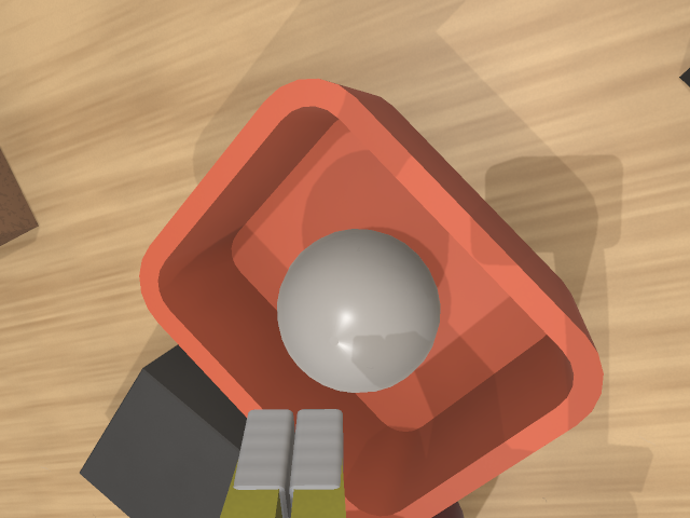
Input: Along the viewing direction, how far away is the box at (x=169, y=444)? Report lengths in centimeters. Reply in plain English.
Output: The distance between the lens and the box at (x=169, y=444) is 22 centimeters.
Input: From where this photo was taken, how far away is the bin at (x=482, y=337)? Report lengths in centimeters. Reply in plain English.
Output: Along the camera's viewing axis, the bin at (x=482, y=337) is 19.7 centimeters out.
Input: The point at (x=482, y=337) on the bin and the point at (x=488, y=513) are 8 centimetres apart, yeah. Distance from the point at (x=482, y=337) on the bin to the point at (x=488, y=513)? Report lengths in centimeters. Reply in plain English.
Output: A straight line from the point at (x=482, y=337) on the bin to the point at (x=488, y=513) would be 8 centimeters long.
